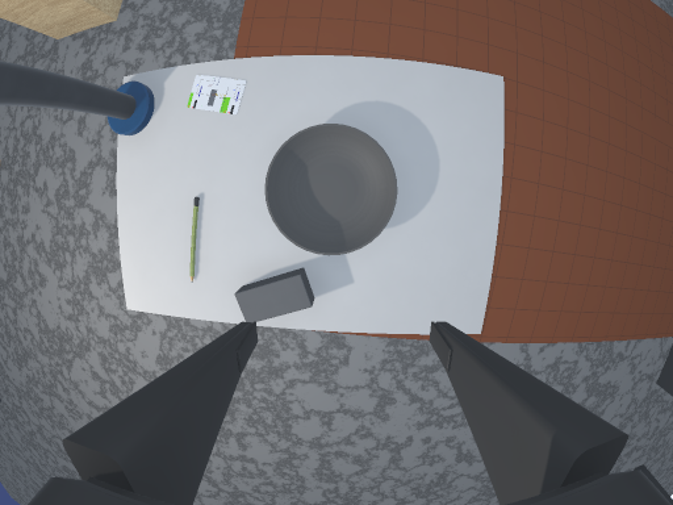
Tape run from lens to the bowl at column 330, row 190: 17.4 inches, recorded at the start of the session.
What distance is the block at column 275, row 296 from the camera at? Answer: Roughly 17.3 inches
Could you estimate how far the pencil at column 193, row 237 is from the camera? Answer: Roughly 18 inches
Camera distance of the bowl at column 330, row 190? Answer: 17.4 inches
